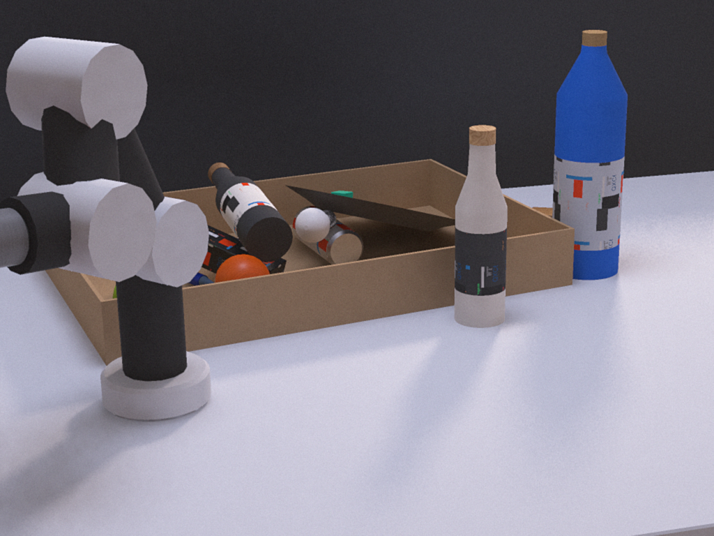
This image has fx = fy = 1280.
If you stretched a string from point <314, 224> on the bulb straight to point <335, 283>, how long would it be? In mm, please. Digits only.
153
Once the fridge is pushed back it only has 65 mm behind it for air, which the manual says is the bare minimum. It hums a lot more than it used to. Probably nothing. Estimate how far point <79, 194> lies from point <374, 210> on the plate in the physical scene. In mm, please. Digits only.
634
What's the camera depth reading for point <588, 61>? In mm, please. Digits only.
1584
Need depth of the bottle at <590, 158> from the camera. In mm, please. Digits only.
1597
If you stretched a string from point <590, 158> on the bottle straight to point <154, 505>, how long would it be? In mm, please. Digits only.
754
